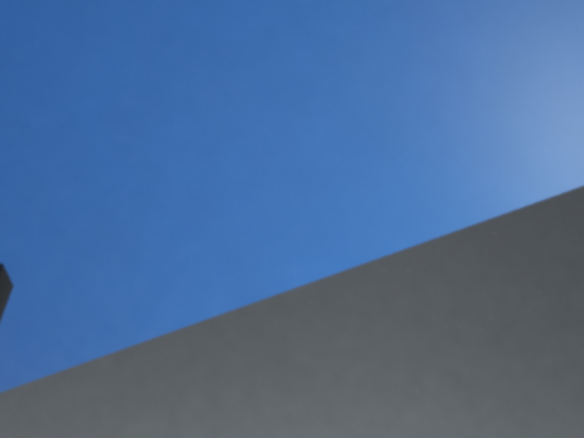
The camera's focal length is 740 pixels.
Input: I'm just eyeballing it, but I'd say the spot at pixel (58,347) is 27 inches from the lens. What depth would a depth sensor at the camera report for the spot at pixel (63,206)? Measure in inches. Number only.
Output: 23.5
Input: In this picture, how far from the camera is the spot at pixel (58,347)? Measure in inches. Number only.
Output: 30.8
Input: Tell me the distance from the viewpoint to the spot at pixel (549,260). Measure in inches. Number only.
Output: 80.8
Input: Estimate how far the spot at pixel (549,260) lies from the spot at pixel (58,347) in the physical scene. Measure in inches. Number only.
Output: 62.7
